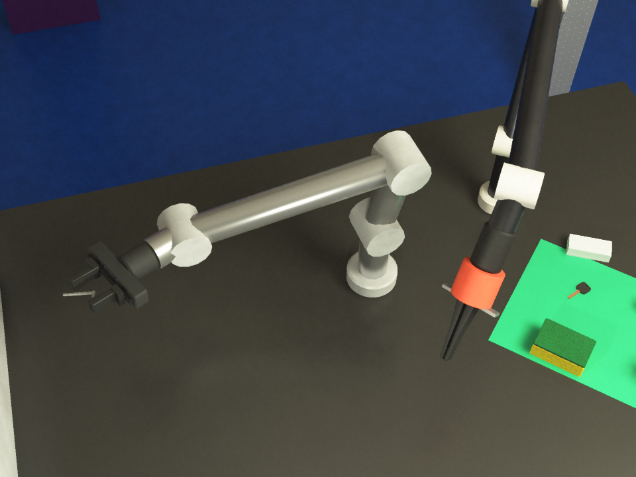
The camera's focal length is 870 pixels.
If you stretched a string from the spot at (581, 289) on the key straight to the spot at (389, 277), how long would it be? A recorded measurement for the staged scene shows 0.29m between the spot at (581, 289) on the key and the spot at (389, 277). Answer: 0.29m.
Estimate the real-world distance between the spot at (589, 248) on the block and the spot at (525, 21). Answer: 1.49m.
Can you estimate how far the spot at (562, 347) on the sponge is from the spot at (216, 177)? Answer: 0.61m.
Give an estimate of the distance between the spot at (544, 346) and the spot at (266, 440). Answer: 0.41m.
